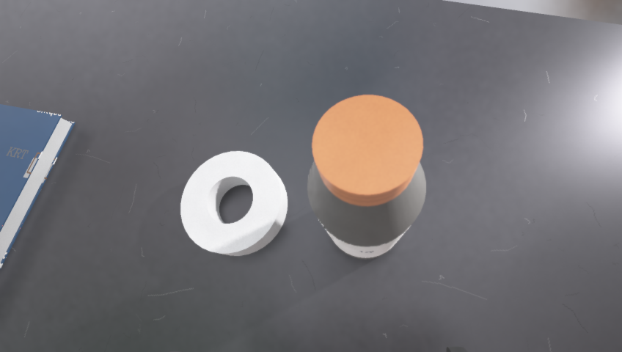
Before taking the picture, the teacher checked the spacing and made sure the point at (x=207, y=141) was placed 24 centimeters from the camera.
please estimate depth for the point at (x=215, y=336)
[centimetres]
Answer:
roughly 19.3 centimeters
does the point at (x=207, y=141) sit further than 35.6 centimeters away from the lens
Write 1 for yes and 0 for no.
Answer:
0
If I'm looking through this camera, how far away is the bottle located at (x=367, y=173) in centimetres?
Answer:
roughly 8.1 centimeters
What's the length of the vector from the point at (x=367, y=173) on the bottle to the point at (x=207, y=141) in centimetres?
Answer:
roughly 18.7 centimeters
